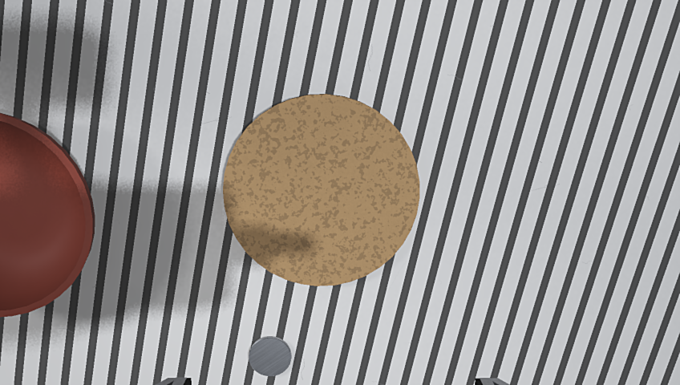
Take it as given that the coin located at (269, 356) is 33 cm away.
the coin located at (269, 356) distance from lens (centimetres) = 33
